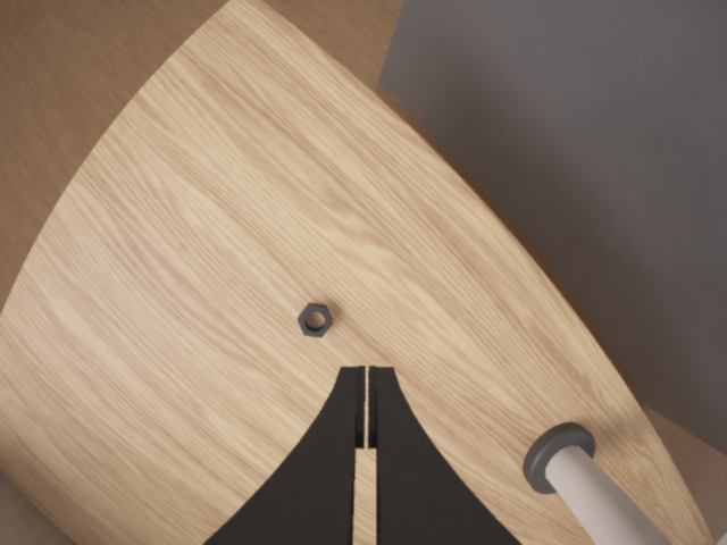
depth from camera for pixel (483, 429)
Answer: roughly 13.6 inches
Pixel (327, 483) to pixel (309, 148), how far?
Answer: roughly 11 inches
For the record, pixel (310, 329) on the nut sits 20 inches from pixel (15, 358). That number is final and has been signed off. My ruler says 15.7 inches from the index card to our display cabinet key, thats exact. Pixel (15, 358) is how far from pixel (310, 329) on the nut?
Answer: 20 inches
